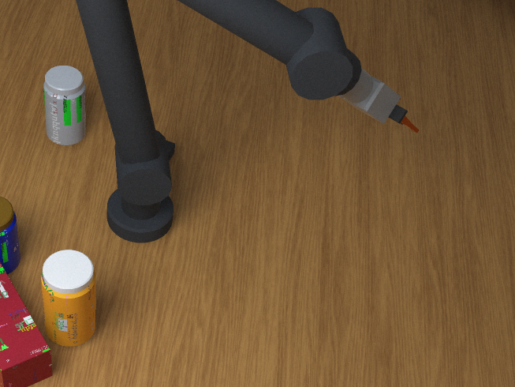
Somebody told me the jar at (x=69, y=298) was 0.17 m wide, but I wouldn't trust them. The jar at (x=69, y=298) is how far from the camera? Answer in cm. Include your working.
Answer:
True span ≈ 7.2 cm
Edge pixels: (42, 298), (95, 298)
Span in pixels = 95 - 42 = 53 px
Focal length ≈ 870 px
Depth = focal length · true span / span in pixels = 870 · 7.2 / 53 = 118.2 cm
